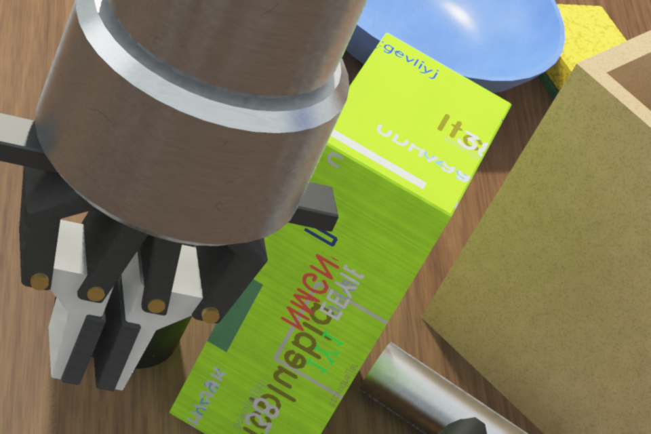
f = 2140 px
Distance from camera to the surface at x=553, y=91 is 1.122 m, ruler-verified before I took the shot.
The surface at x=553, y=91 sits 1.122 m from the camera.
